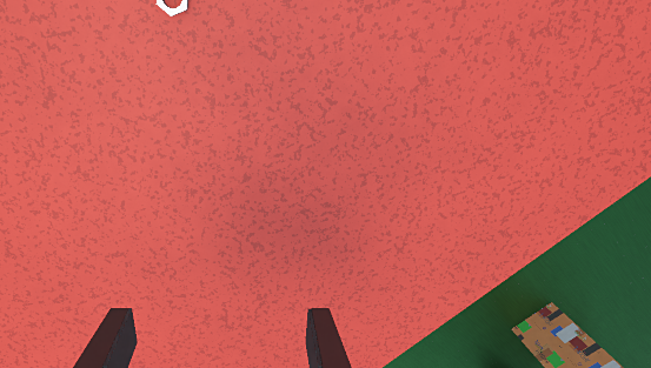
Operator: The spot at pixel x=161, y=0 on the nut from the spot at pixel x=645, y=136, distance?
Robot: Approximately 26.2 centimeters
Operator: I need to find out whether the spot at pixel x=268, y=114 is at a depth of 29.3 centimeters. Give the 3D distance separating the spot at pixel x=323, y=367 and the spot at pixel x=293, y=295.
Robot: Approximately 16.3 centimeters
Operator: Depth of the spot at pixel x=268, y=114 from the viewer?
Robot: Approximately 20.8 centimeters
